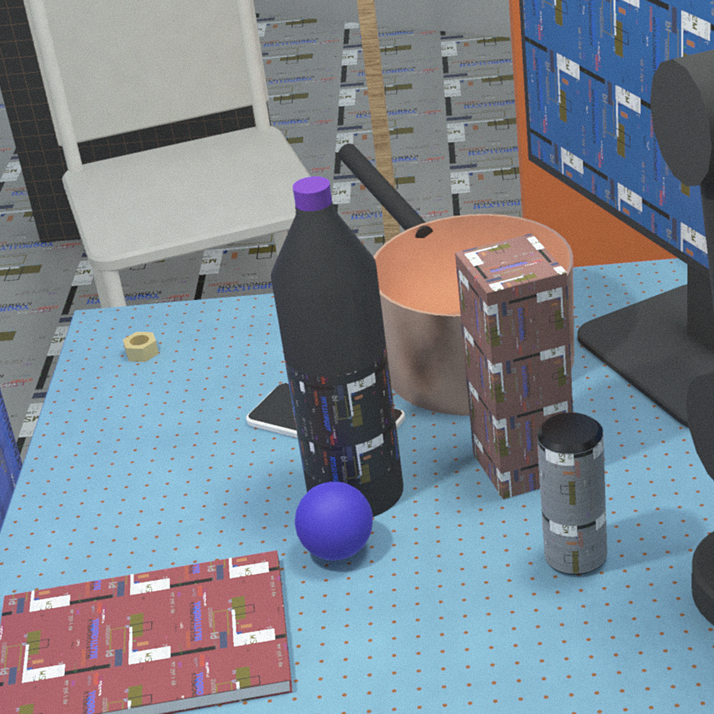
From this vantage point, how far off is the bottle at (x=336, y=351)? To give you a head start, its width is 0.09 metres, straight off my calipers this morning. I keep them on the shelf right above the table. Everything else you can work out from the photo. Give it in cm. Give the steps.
Physical span = 9.0 cm (as stated)
Edges: (283, 354), (385, 341)
Apparent span = sqrt((385 - 283)^2 + (354 - 341)^2) = 103 px
Focal length ≈ 1530 px
Depth = focal length * physical span / apparent span = 1530 * 9.0 / 103 = 133.7 cm
